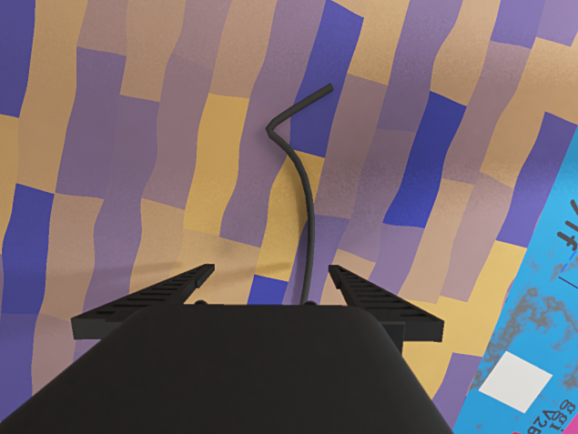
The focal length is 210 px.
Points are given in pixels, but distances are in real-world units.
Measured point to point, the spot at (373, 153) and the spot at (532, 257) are 6 inches apart.
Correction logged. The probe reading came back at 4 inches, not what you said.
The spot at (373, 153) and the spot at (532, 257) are 4 inches apart.
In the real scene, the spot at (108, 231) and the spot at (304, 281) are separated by 4 inches, point to point.
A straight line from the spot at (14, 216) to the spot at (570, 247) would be 11 inches long.
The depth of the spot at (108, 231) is 4 inches.
